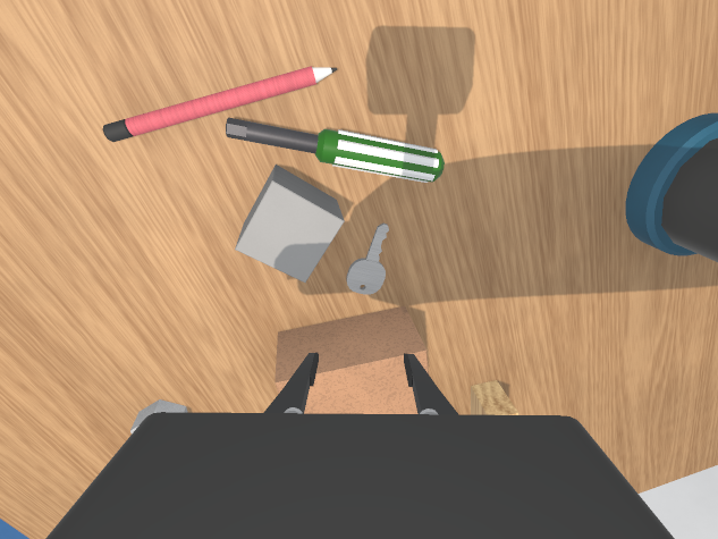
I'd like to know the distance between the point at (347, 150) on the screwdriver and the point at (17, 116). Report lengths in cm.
15.9 centimeters
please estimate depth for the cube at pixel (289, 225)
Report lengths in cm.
18.6 centimeters
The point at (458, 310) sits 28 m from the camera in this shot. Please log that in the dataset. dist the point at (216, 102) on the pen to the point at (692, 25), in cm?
26.2 centimeters
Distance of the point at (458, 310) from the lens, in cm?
Roughly 27.5 centimeters. The 28 m figure must have the wrong number or unit.
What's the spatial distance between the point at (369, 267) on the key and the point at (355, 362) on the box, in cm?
6.1 centimeters
